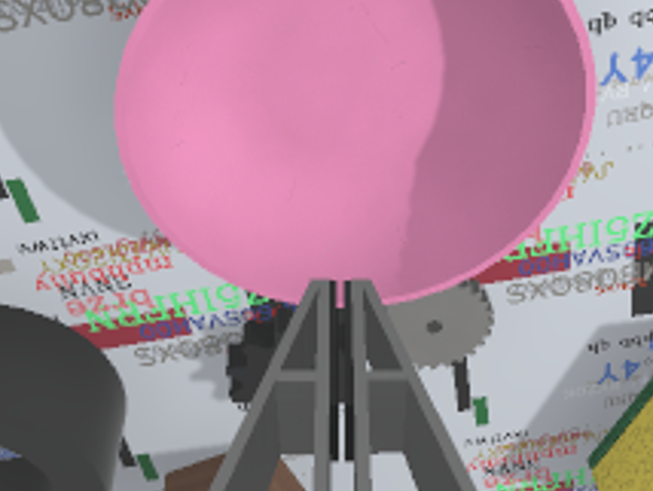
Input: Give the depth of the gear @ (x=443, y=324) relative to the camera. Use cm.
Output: 34cm
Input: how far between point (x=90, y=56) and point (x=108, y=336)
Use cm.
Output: 12.5cm
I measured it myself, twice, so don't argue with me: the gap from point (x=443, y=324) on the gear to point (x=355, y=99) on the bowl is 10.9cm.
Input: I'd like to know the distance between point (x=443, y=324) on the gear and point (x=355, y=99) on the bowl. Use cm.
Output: 10.9cm
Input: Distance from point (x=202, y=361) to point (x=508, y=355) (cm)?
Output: 12.9cm
